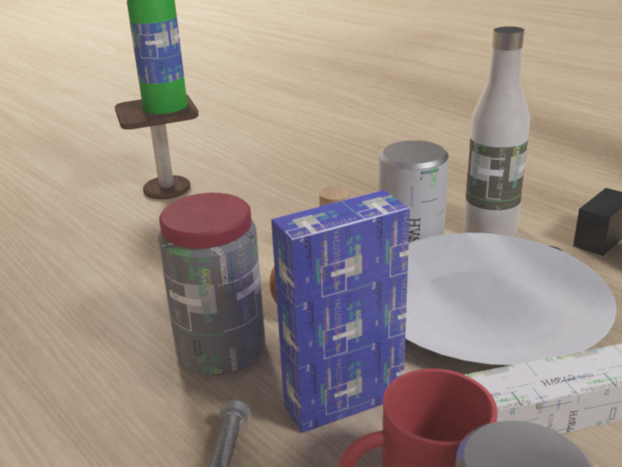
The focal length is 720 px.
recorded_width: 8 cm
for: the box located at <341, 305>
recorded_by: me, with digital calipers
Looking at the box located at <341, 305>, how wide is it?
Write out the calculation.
Physical size ≈ 8.0 cm (as stated)
There's nothing to calculate: the width is 8.0 cm.
